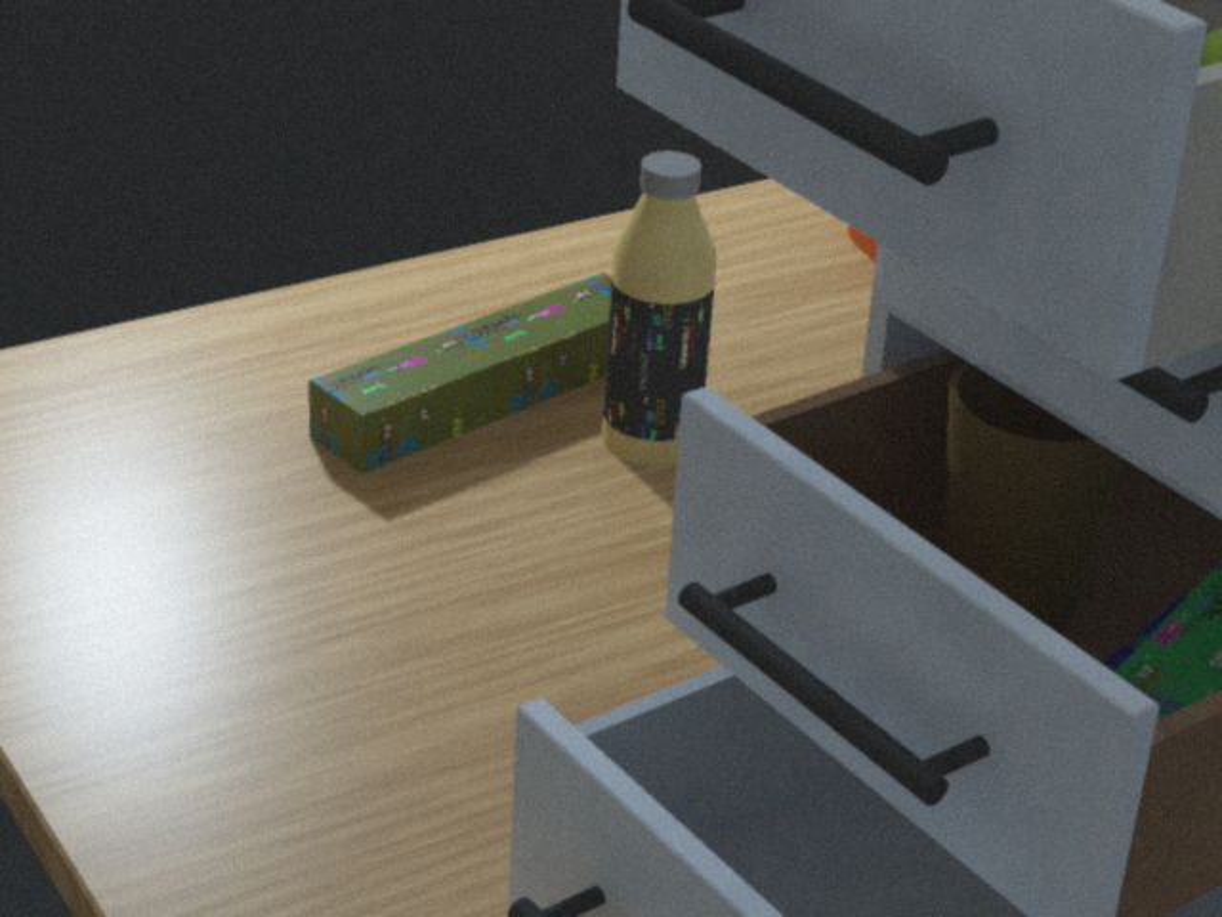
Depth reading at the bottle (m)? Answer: 1.288
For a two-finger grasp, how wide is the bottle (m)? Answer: 0.054
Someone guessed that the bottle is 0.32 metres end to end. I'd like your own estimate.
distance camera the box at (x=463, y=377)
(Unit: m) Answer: 1.334
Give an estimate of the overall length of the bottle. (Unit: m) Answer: 0.169
